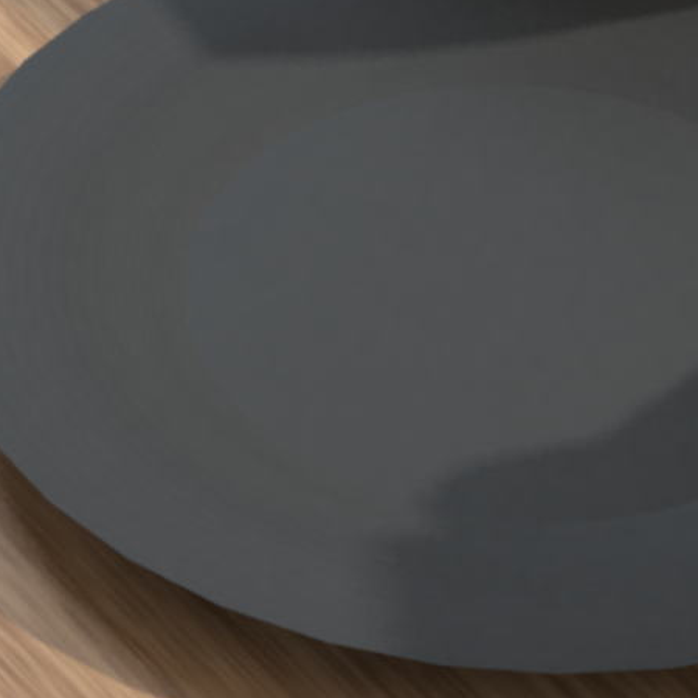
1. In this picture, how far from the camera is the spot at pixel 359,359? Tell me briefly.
0.87 meters or so.
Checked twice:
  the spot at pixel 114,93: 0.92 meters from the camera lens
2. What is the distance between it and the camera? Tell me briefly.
0.92 meters, as you mentioned.
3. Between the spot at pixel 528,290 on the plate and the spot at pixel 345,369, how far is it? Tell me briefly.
It comes to 0.05 meters.
